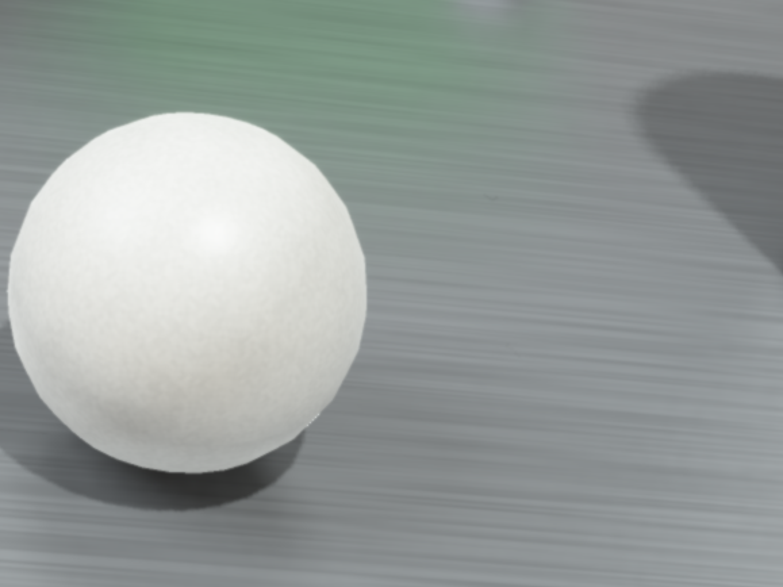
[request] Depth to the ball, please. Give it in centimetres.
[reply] Roughly 18.8 cm.
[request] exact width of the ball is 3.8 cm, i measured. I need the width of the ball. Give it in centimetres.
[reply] 3.8 cm
